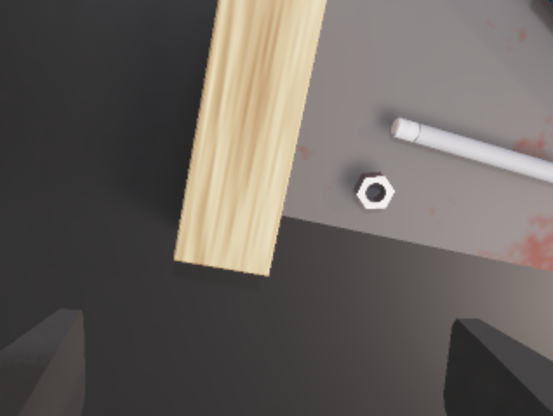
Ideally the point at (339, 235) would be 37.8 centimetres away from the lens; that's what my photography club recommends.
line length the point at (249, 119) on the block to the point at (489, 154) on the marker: 14.7 centimetres
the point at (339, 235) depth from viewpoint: 38.4 centimetres
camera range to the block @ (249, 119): 30.8 centimetres
